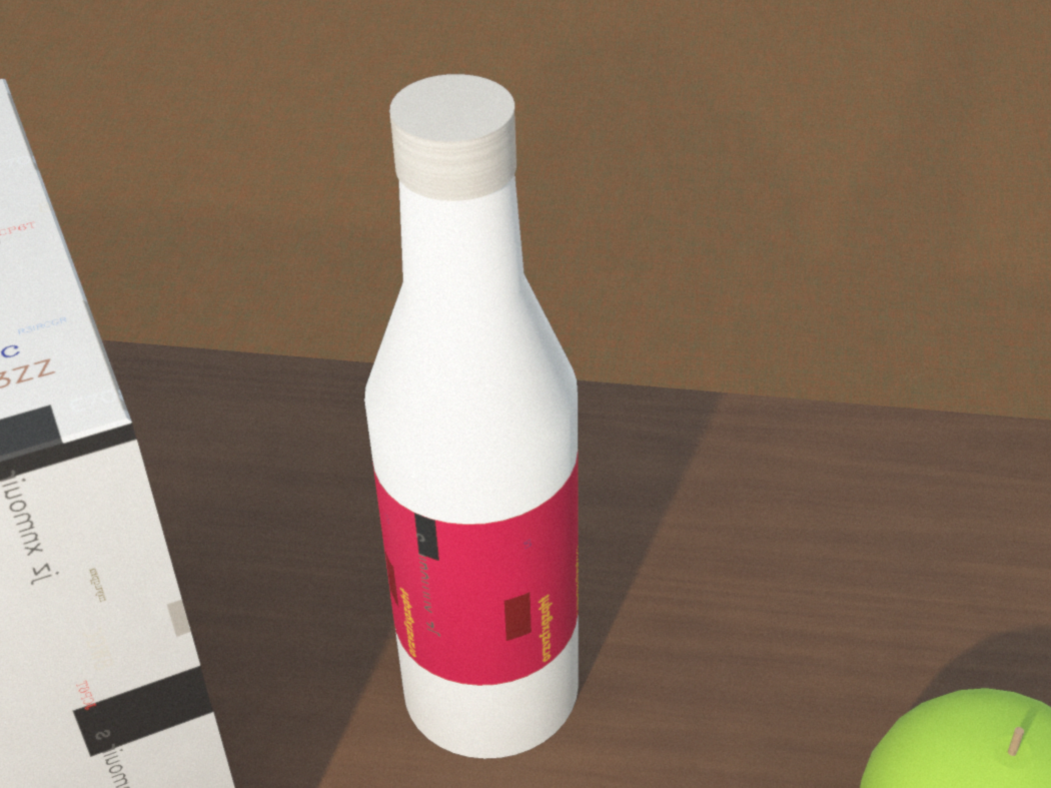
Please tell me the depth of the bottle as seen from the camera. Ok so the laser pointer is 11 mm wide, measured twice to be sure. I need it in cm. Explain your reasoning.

Physical span ≈ 5.8 cm
Edges: (367, 416), (577, 415)
Apparent span = √((577 - 367)² + (416 - 415)²) = 210 px
Focal length ≈ 1510 px
Depth = focal length · physical span / apparent span = 1510 · 5.8 / 210 = 41.7 cm
